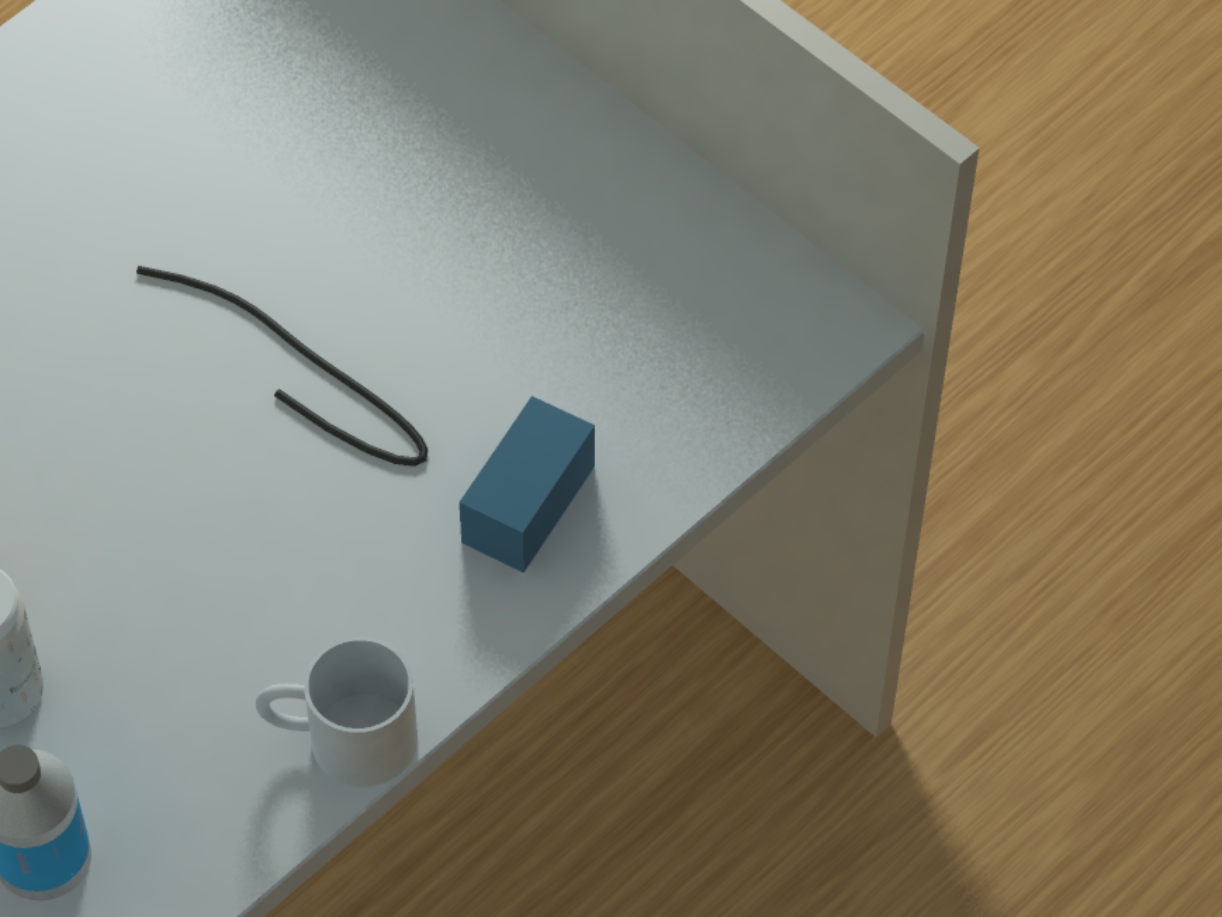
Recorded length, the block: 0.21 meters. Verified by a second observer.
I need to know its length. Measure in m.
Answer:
0.21m.
